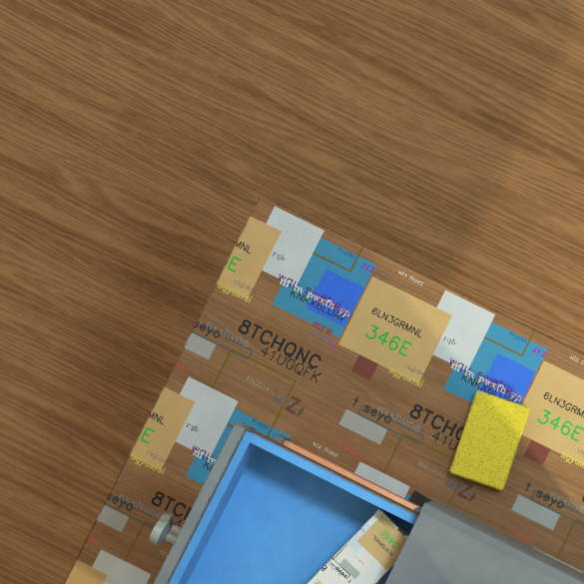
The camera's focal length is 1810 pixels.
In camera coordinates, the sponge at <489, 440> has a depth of 2.2 metres.
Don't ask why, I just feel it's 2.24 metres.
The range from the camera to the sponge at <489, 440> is 2.2 metres.
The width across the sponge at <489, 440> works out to 0.07 metres.
